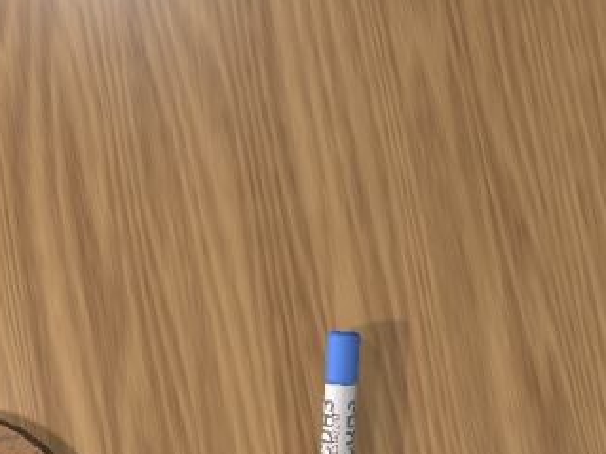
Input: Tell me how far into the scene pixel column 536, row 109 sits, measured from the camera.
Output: approx. 21.6 cm
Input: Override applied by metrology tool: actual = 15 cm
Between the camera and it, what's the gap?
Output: 15 cm
